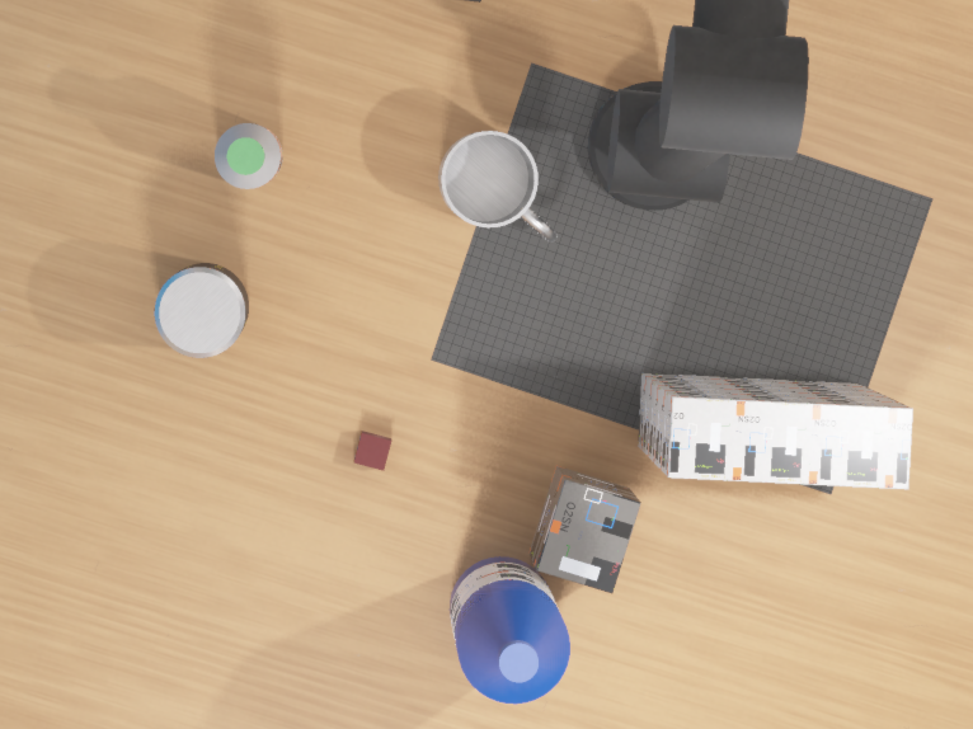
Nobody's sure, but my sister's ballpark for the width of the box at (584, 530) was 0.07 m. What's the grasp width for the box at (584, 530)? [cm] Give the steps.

Distance ≈ 280.8 cm
Opposite edges: (540, 516), (627, 543)
Apparent span = √((627 − 540)² + (543 − 516)²) = 91 px
Focal length ≈ 3450 px
Actual span = distance × apparent span / focal length = 280.8 × 91 / 3450 = 7.4 cm
